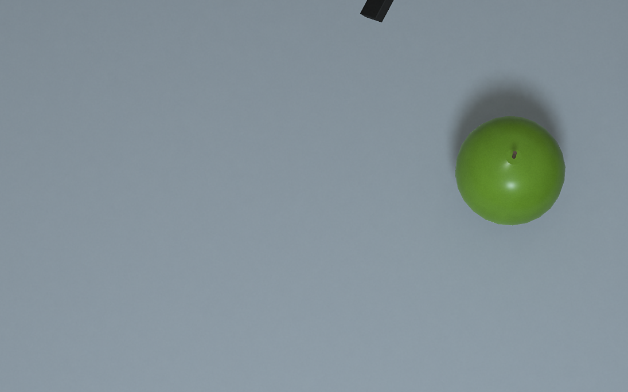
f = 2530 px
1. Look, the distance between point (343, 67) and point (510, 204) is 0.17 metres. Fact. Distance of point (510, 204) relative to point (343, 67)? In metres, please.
It comes to 0.17 metres.
